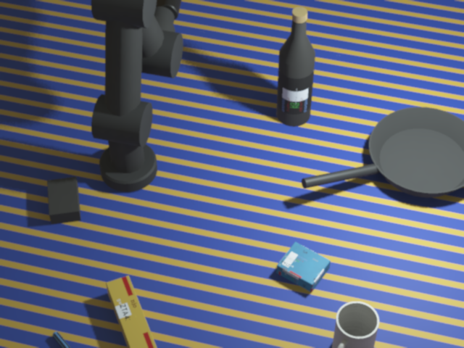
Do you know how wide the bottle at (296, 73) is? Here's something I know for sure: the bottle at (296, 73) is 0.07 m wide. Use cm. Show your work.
True size = 7.0 cm (given)
No estimate is needed, so the answer is 7.0 cm.
